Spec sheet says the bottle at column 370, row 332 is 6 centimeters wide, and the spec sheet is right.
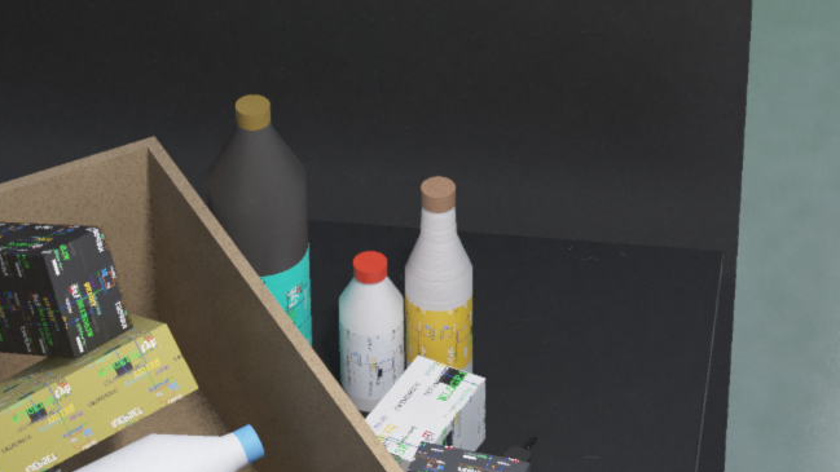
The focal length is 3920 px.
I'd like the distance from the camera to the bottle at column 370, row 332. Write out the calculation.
Actual span ≈ 6.0 cm, as given
Opposite edges: (339, 331), (403, 331)
Span in pixels = 403 − 339 = 64 px
Depth = focal length × actual span / span in pixels = 3920 × 6.0 / 64 = 367.5 cm
